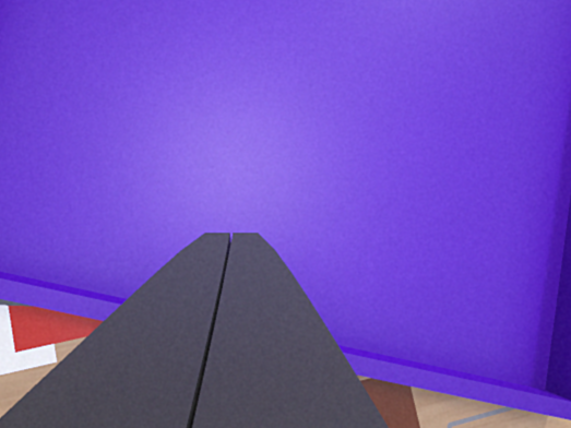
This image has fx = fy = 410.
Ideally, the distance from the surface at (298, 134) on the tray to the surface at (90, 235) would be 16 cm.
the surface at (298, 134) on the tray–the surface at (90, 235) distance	9.1 cm
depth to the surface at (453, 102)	18 cm
